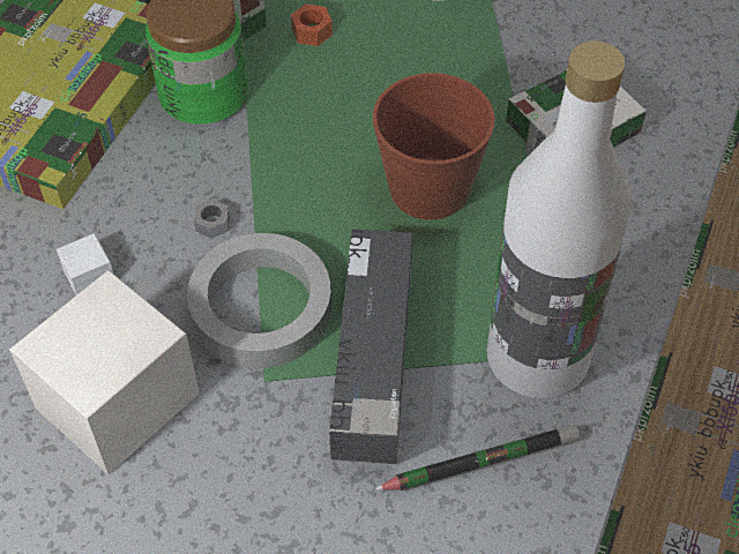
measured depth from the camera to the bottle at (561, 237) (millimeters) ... 763
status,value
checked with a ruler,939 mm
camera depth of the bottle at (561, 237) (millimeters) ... 939
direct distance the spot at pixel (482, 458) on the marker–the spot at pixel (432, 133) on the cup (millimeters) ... 347
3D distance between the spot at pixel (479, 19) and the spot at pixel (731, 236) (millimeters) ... 1332
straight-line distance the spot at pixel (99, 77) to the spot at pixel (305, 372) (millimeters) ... 396
